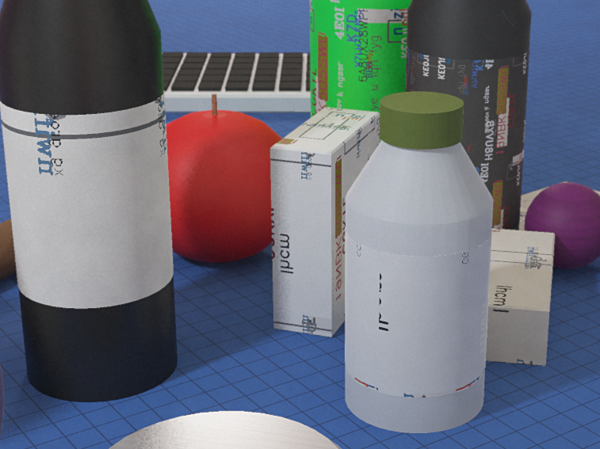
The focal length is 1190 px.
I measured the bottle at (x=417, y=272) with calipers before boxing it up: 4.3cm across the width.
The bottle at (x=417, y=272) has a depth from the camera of 34.4cm.
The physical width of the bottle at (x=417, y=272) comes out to 4.3cm.
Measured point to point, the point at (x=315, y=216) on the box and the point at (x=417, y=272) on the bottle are 7.3cm apart.
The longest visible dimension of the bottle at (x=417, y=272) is 10.3cm.
